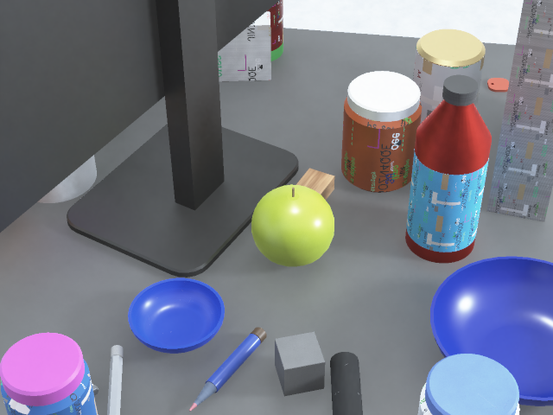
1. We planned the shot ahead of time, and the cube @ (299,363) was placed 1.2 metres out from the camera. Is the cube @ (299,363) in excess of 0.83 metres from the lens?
Yes
